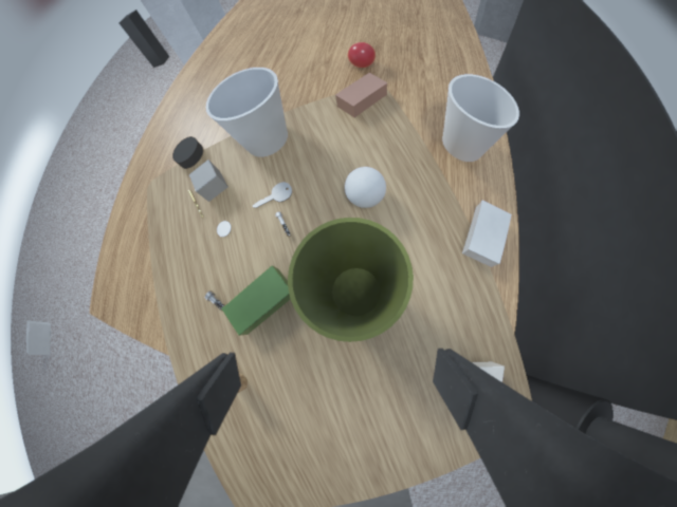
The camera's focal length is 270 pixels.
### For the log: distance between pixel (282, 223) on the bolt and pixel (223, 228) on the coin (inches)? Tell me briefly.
Pixel (282, 223) on the bolt and pixel (223, 228) on the coin are 3.1 inches apart.

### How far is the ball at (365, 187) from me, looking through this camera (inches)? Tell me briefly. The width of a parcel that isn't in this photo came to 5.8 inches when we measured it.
The ball at (365, 187) is at a depth of 9.8 inches.

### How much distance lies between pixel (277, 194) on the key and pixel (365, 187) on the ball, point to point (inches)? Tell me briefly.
Pixel (277, 194) on the key and pixel (365, 187) on the ball are 4.3 inches apart.

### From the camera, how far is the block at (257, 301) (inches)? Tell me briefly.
Seen from the camera, the block at (257, 301) lies at a depth of 9.9 inches.

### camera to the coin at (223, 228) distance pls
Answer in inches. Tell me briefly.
The coin at (223, 228) sits 11.7 inches from the camera.

